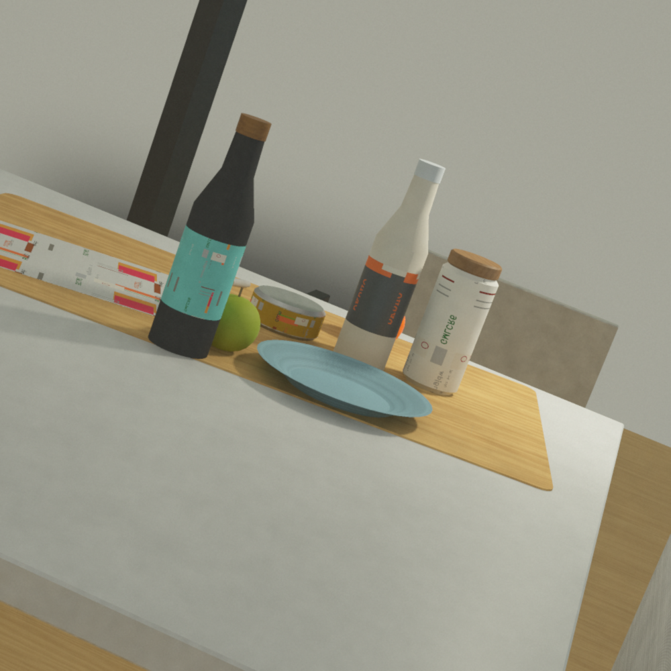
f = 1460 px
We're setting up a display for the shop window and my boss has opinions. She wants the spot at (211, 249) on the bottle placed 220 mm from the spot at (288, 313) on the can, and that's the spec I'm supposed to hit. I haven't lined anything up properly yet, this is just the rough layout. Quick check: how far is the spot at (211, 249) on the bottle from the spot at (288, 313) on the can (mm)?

around 251 mm

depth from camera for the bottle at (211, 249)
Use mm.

around 1349 mm

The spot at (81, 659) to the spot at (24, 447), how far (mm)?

around 1626 mm

